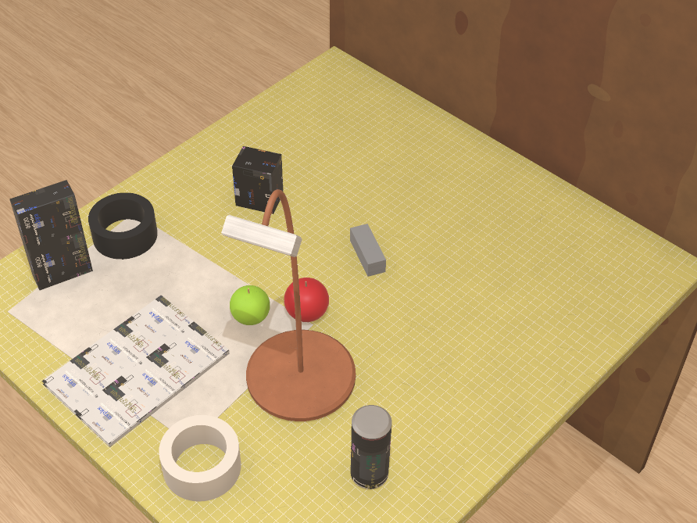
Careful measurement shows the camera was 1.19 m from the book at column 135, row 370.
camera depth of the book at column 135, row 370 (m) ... 1.19
